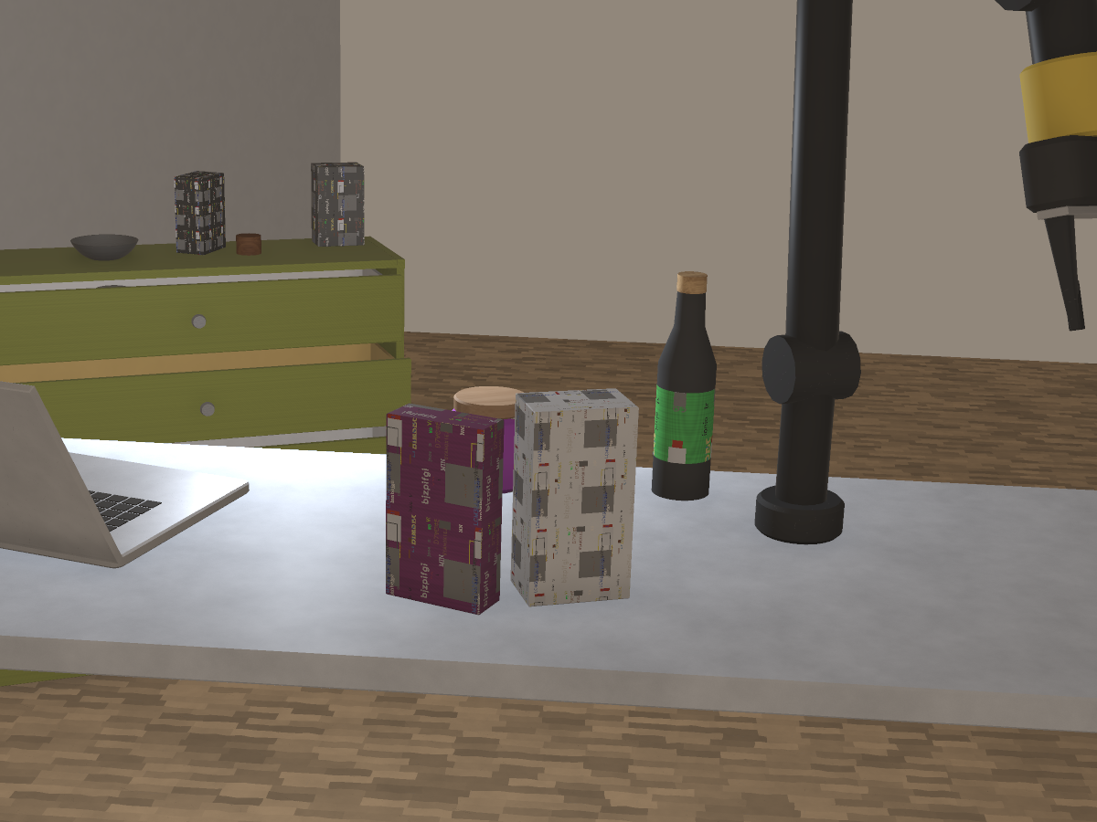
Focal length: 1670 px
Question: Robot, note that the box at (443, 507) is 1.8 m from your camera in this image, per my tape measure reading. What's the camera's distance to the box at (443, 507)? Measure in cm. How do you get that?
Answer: Depth: about 180.0 cm (your figure)
So the depth is 180.0 cm.
